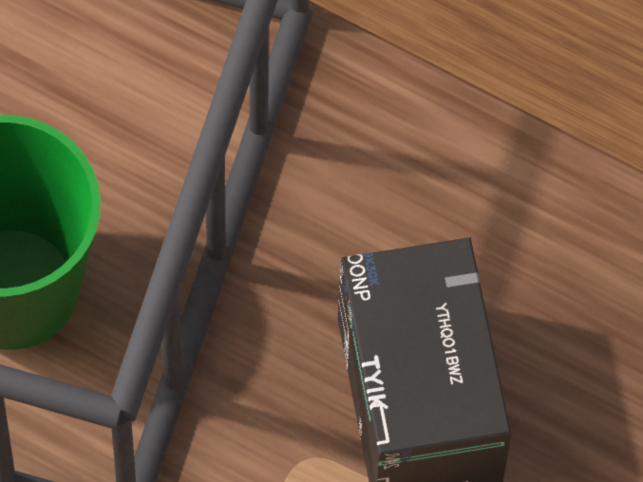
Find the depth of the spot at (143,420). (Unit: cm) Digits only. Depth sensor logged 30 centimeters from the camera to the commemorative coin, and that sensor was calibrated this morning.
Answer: 151
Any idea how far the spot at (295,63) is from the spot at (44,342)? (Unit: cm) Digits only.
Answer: 15
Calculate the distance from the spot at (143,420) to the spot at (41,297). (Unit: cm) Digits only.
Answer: 8
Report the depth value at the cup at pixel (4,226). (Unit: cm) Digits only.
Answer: 153
